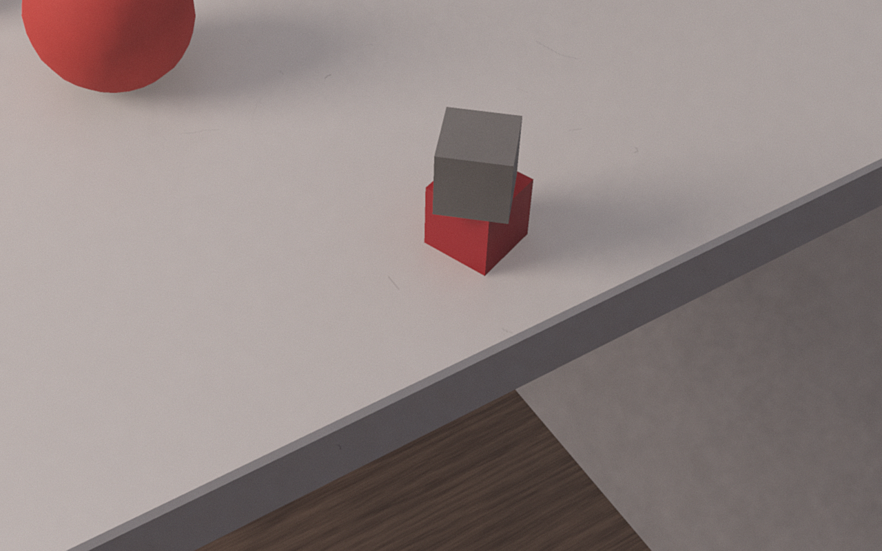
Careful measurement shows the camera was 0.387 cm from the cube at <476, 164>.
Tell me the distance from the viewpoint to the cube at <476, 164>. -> I think there's been a mix-up: it looks like 0.387 m, not 0.387 cm.
